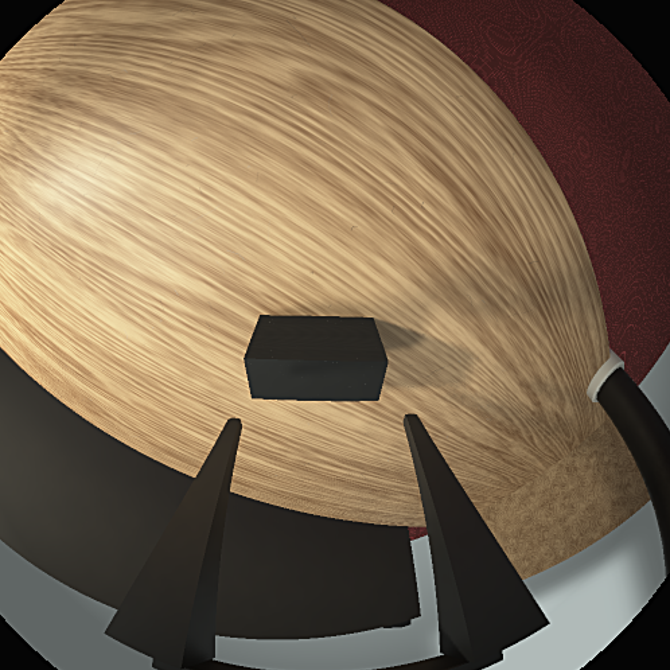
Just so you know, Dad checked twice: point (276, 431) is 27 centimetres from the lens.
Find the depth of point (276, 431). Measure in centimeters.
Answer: 27cm.
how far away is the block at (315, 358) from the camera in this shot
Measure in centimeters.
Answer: 15.2cm.
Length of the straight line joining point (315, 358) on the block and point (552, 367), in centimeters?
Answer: 30cm.
